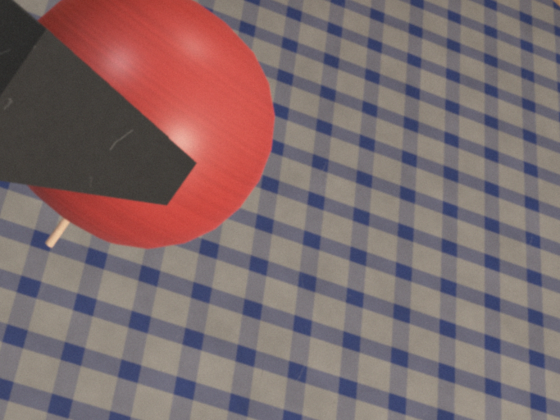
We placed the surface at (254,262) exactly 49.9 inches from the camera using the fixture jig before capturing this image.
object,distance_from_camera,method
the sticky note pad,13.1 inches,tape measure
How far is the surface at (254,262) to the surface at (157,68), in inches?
38.3
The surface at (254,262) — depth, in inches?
49.9
